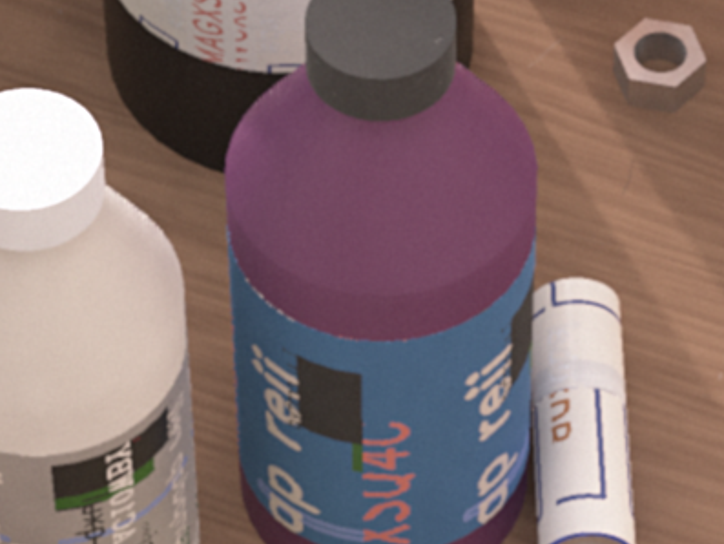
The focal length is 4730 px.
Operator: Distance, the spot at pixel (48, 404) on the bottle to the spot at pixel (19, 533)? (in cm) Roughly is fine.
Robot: 5 cm.
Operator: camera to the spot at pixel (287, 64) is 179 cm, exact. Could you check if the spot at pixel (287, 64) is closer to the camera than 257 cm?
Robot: Yes.
